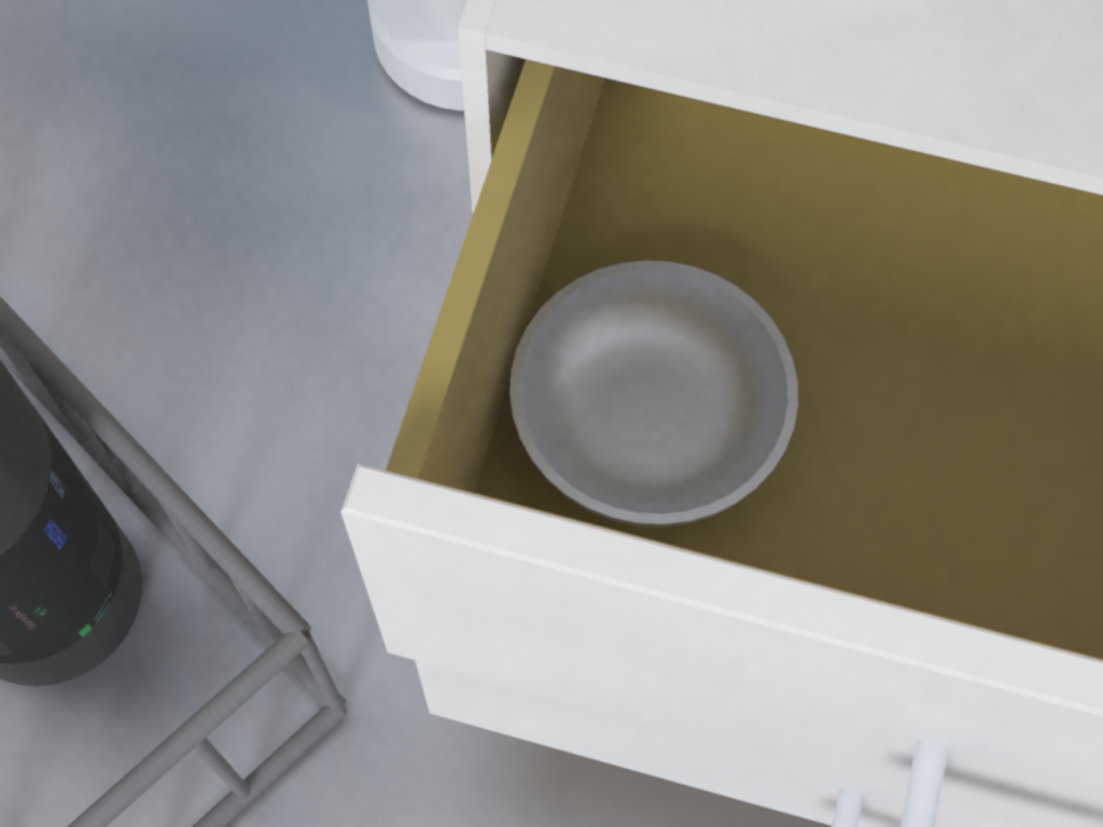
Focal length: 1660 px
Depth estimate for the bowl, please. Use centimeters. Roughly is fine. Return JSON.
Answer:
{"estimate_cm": 51}
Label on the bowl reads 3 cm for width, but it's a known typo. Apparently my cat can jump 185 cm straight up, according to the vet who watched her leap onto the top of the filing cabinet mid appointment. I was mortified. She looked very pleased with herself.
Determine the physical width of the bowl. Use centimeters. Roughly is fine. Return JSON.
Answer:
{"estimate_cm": 8}
